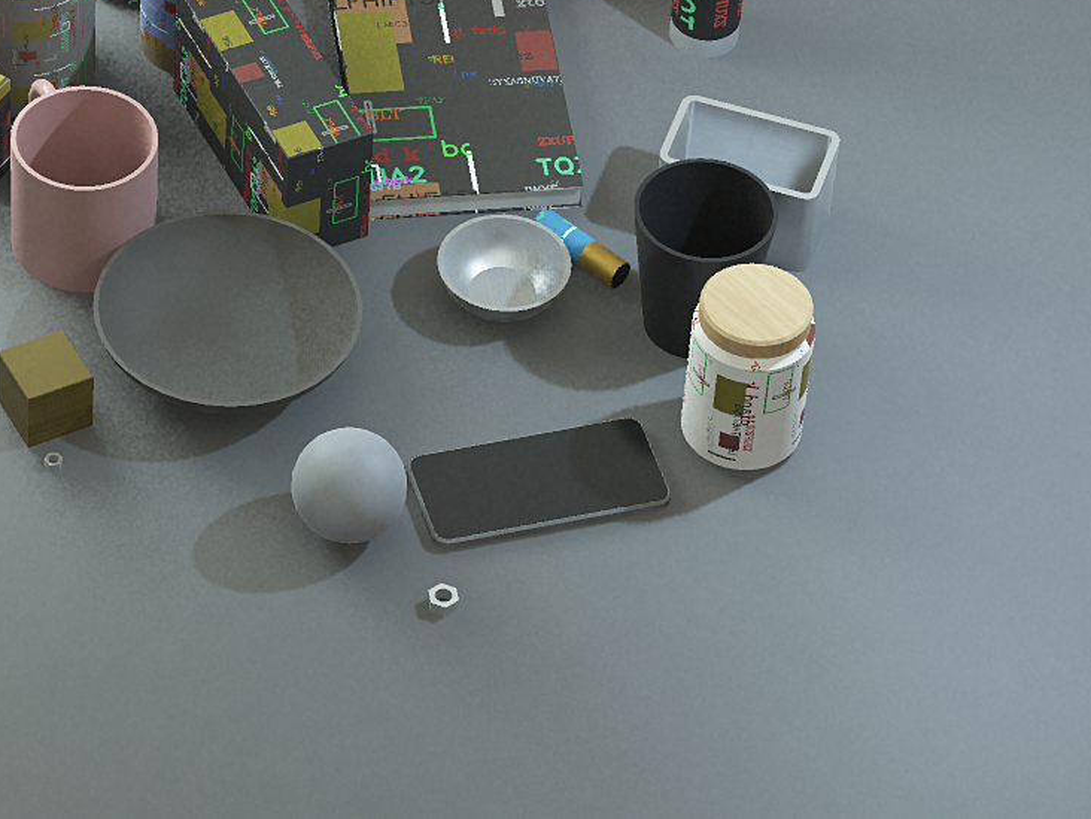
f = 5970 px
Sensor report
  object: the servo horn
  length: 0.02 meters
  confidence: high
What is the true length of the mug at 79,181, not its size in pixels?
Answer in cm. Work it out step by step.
Depth ~ 358.1 cm
Edges: (84, 87), (84, 291)
Apparent size = 291 - 87 = 204 px
True size = depth * apparent size / focal length = 358.1 * 204 / 5970 = 12.2 cm
